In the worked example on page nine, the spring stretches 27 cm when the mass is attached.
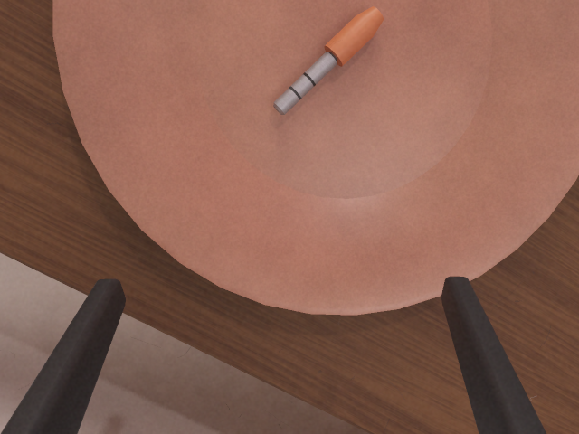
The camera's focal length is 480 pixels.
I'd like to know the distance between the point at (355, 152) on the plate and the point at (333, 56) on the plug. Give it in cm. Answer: 4 cm.
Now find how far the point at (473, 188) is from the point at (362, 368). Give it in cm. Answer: 9 cm.
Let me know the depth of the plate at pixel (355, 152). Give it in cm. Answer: 20 cm.
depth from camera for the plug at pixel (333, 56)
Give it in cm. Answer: 18 cm.
